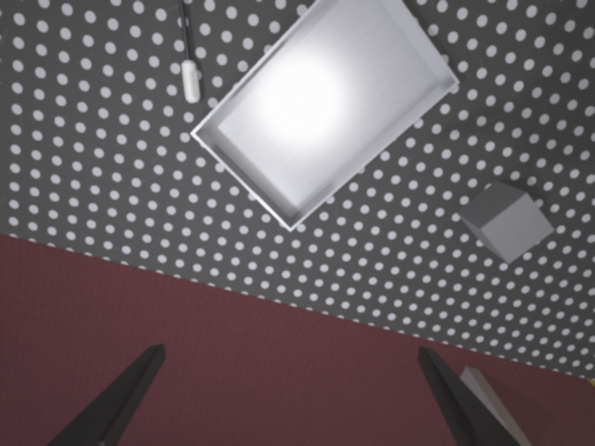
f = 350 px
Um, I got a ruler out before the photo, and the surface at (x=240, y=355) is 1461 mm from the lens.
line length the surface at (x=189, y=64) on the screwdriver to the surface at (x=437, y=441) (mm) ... 1949
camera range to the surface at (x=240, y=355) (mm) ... 1461
